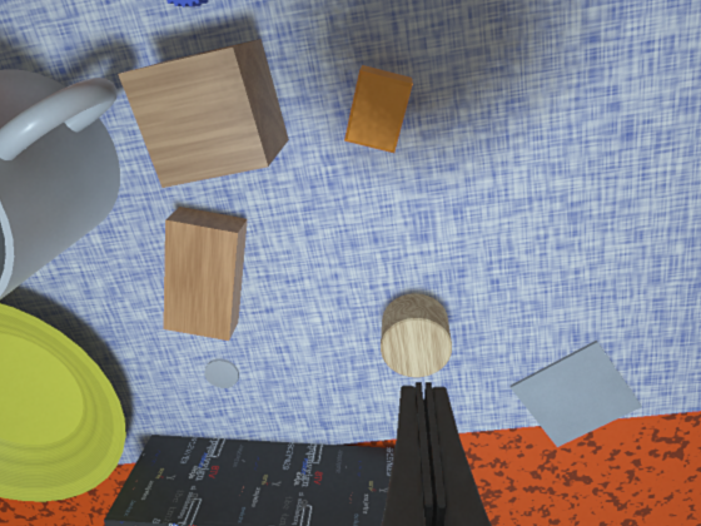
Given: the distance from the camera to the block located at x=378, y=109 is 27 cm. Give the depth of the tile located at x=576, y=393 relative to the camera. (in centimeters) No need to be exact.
37

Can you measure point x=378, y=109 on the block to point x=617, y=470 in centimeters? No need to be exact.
32

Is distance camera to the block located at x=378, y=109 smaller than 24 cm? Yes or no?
no

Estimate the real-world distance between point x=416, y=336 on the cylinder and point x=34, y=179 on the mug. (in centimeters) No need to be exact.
21

